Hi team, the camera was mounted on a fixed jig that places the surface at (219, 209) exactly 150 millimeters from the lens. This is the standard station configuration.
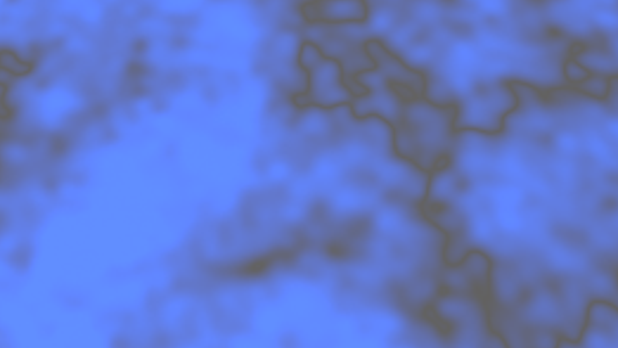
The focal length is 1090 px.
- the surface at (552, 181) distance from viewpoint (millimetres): 153
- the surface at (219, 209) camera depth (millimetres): 150
